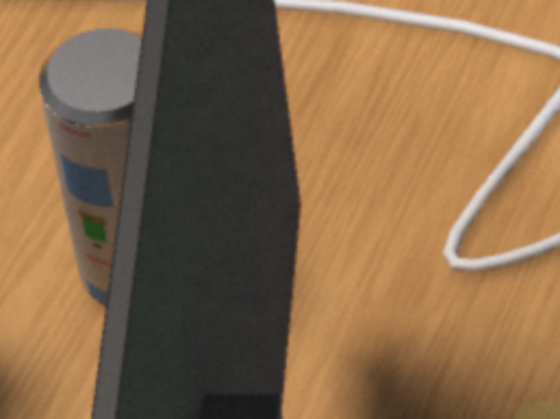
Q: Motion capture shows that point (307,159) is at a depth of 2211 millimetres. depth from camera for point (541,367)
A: Depth: 2095 millimetres.
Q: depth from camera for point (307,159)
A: The camera is 2211 millimetres from point (307,159).
